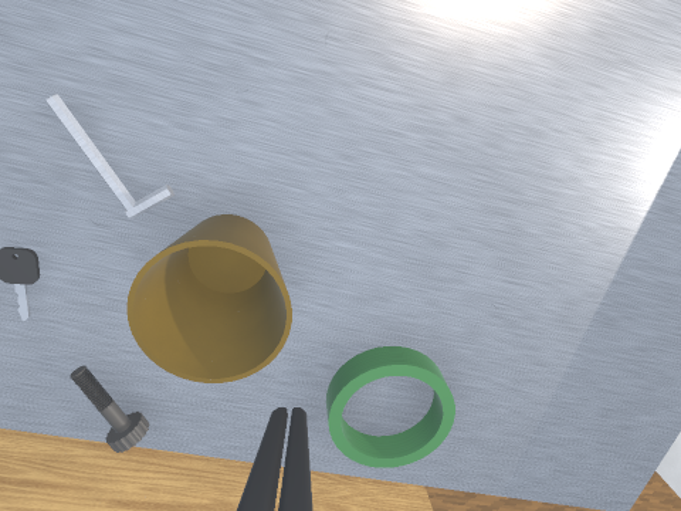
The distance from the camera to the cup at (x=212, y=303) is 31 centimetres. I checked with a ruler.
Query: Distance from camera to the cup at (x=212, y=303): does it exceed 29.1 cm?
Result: Yes
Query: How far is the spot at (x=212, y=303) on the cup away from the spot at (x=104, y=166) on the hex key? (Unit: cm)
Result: 10.5 cm
